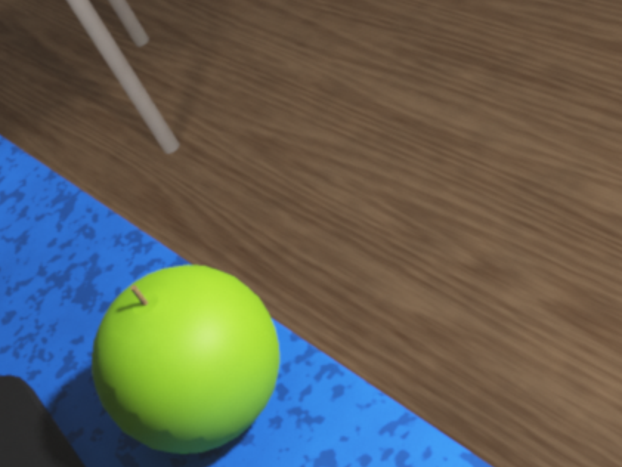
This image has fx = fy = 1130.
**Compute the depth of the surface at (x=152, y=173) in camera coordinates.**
The depth at the surface at (x=152, y=173) is 1836 millimetres.

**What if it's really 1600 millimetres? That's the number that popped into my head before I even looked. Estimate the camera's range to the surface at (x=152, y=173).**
In camera coordinates, the surface at (x=152, y=173) has a depth of 1836 millimetres.

